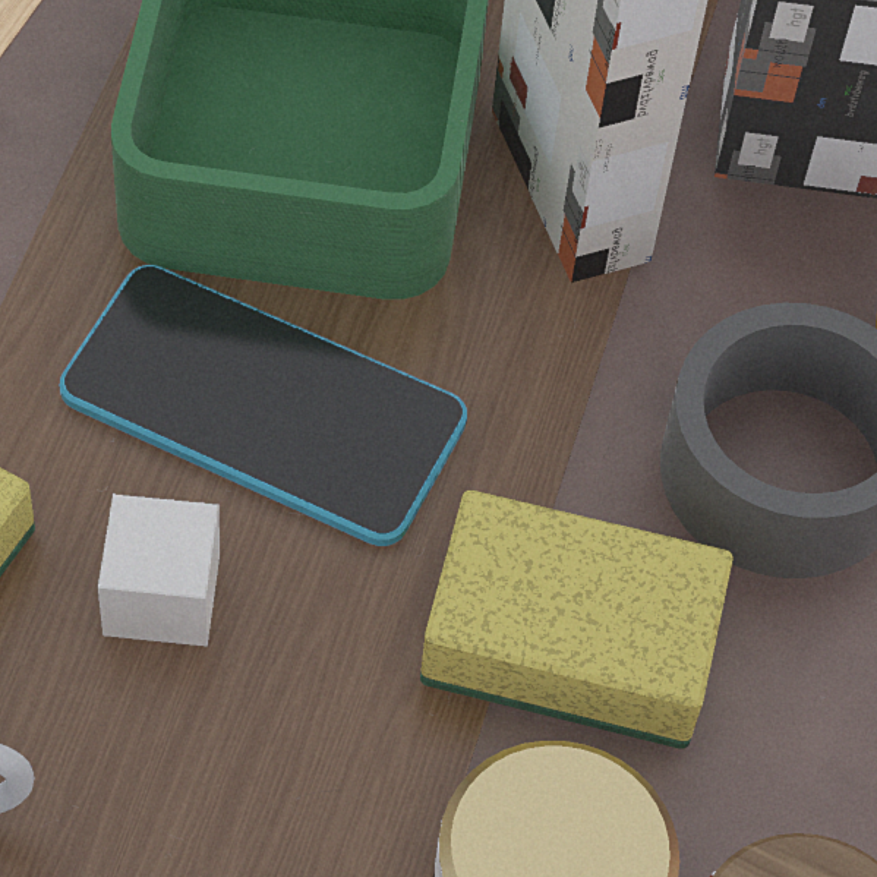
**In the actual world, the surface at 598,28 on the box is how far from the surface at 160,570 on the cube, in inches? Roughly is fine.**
It comes to 10 inches.

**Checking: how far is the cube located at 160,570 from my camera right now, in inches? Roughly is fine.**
Roughly 39 inches from the viewpoint.

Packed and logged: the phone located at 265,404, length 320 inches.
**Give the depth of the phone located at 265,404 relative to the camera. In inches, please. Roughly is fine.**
Estimated at 42 inches.

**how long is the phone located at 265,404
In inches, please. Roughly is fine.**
It looks closer to 6 inches, so I'd double-check that 320 inches.

